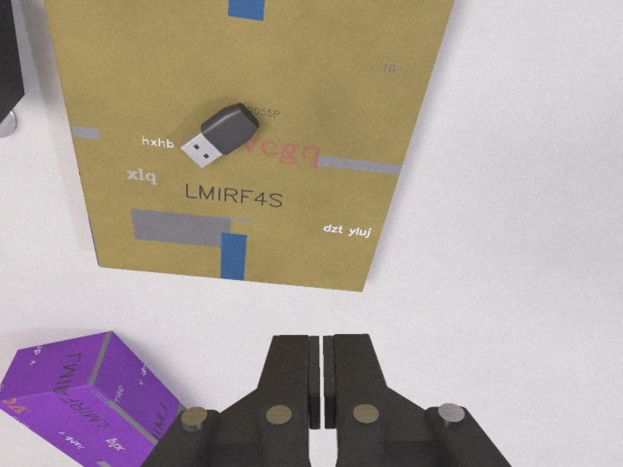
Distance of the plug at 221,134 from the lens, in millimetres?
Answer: 195 millimetres.
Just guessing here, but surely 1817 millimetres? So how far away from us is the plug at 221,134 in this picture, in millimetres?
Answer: 195 millimetres.
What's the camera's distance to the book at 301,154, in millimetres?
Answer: 210 millimetres.
